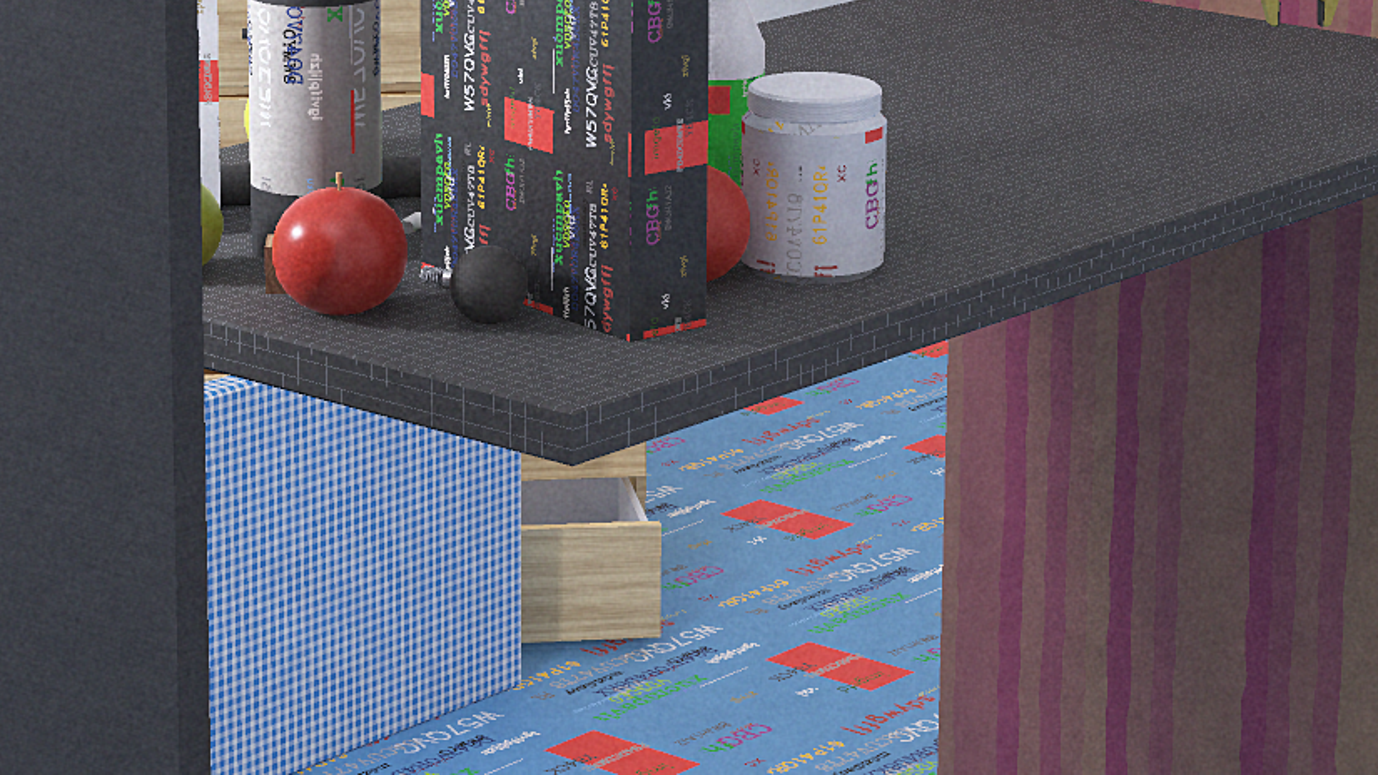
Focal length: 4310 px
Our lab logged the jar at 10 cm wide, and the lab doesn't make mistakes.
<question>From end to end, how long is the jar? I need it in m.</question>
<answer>Approximately 0.15 m</answer>
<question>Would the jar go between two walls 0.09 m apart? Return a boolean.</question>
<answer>False</answer>
